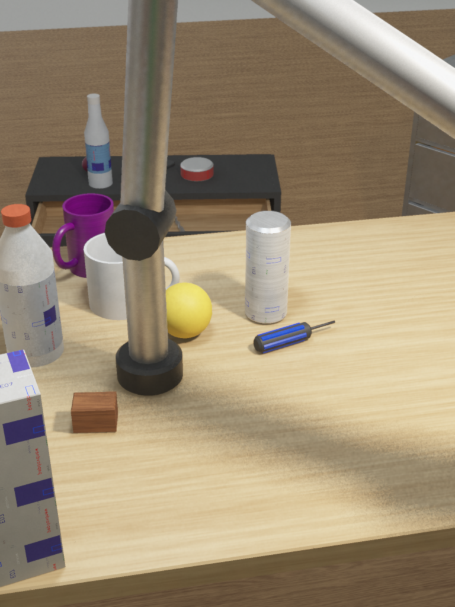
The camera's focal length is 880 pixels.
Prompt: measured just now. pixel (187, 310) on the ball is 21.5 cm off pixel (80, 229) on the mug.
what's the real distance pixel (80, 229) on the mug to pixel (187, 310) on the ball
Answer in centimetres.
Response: 21.5 cm

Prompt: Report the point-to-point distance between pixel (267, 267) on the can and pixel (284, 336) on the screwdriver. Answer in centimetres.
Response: 8.5 cm

